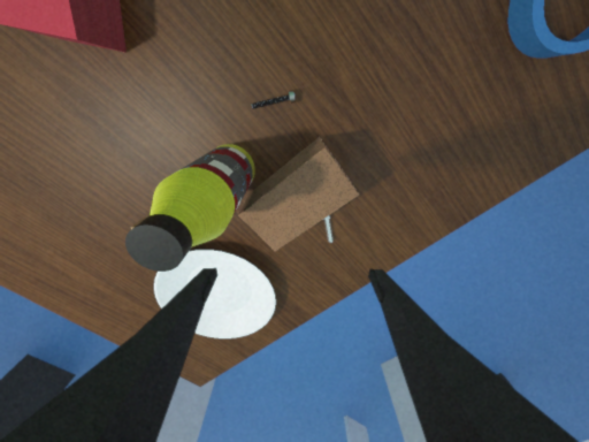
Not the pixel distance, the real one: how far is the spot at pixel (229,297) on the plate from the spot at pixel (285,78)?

30.2cm

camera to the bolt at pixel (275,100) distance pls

22.9cm

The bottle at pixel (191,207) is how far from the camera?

14.3cm

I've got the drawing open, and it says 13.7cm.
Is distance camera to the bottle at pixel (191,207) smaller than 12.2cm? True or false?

false

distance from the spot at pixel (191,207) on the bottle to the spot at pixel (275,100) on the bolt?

14.1cm

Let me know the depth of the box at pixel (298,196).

20.9cm

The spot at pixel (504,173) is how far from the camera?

25.6cm

